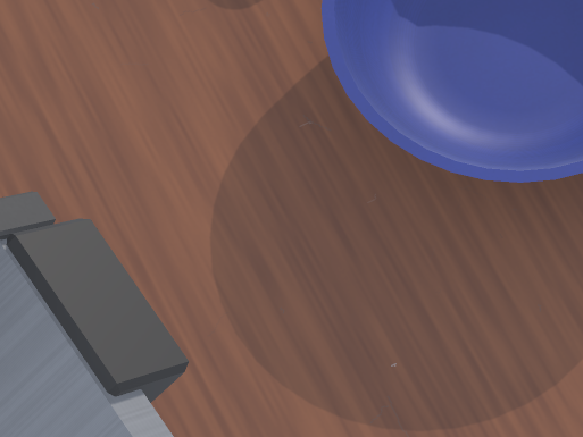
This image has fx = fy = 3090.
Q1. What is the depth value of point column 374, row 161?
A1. Around 729 mm

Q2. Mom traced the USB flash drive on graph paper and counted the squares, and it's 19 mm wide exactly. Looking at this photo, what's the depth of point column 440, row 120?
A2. Around 727 mm

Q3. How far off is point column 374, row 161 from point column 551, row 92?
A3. Around 45 mm

